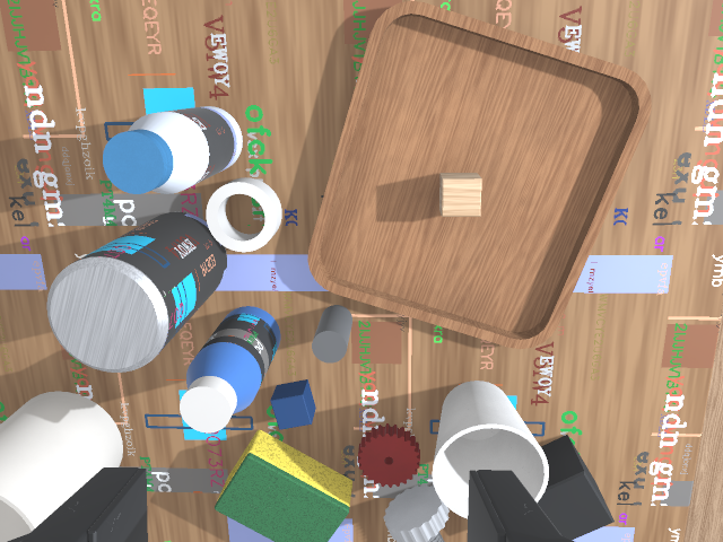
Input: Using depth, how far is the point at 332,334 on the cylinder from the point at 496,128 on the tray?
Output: 6.7 inches
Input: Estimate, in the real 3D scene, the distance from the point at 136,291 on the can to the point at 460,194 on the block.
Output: 7.8 inches
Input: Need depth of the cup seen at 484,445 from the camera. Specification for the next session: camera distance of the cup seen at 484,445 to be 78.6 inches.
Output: 17.9 inches
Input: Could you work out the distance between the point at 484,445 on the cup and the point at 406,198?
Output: 7.7 inches
